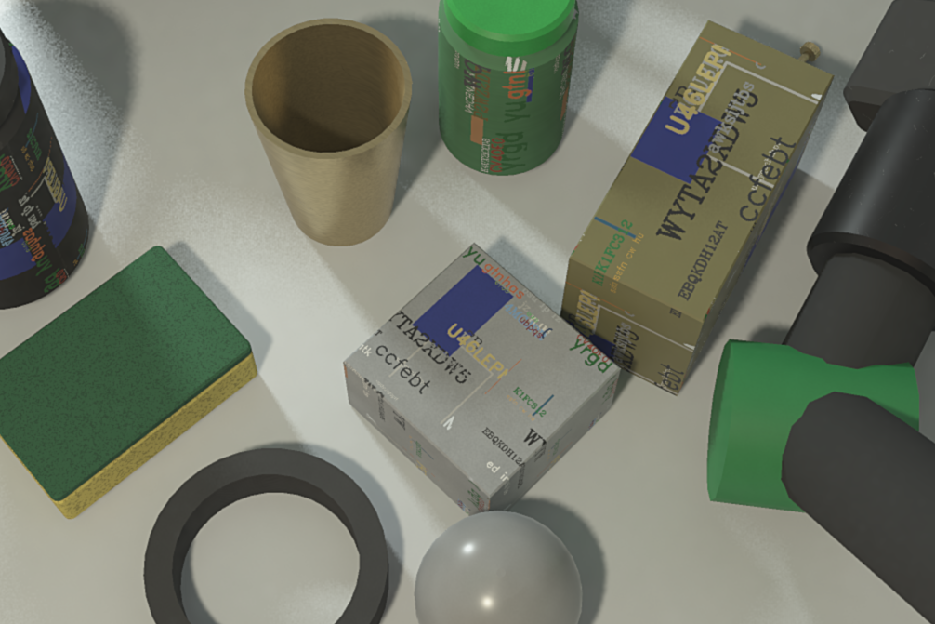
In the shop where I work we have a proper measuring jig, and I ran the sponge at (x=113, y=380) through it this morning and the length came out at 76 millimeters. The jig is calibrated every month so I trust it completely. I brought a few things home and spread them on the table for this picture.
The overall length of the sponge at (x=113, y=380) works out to 76 millimeters.
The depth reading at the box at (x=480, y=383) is 471 millimeters.
